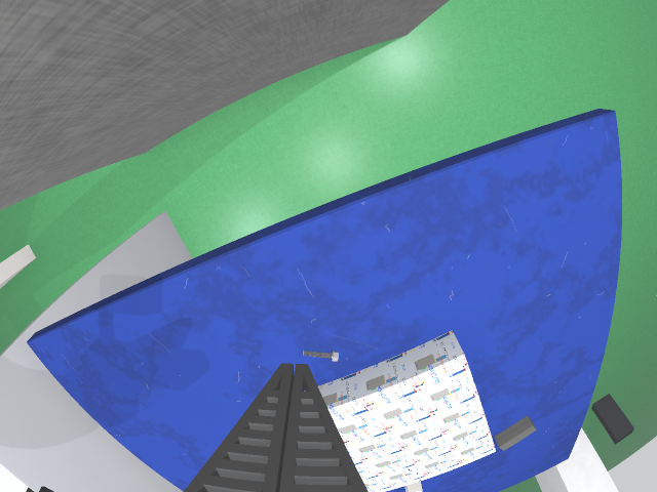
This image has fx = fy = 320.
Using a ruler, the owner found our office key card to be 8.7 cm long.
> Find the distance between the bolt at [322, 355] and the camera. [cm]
31.4 cm.
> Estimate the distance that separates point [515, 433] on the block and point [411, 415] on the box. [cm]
24.3 cm.
